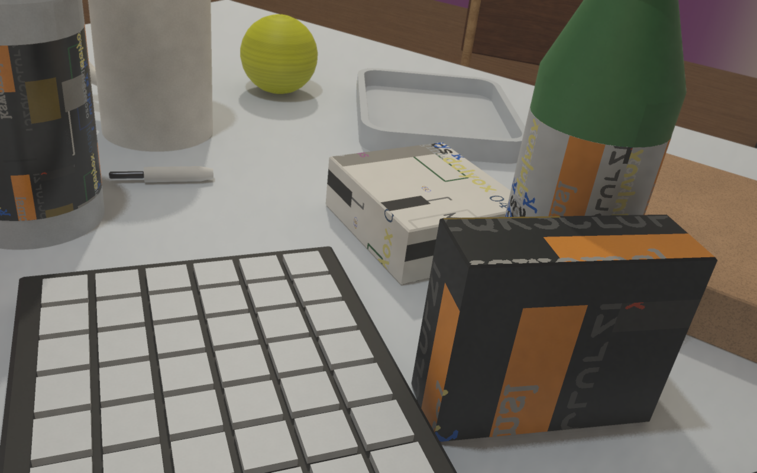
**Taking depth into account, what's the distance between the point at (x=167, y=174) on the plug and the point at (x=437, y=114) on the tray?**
The straight-line distance between the point at (x=167, y=174) on the plug and the point at (x=437, y=114) on the tray is 21.5 cm.

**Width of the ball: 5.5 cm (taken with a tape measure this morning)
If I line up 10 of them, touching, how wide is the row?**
It works out to 55 cm.

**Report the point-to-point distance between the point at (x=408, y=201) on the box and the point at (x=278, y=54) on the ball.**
Measured point to point, the point at (x=408, y=201) on the box and the point at (x=278, y=54) on the ball are 20.9 cm apart.

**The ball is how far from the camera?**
Measured from the camera, the ball is 48.8 cm away.

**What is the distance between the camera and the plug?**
Along the camera's viewing axis, the plug is 38.1 cm out.

